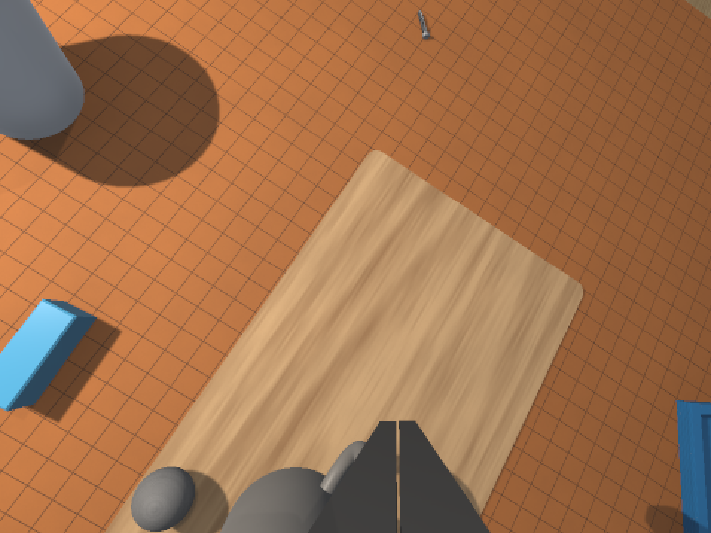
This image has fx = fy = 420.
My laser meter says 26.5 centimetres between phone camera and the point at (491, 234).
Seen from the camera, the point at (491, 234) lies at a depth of 26.5 centimetres.
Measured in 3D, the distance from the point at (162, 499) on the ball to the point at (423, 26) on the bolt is 31 centimetres.
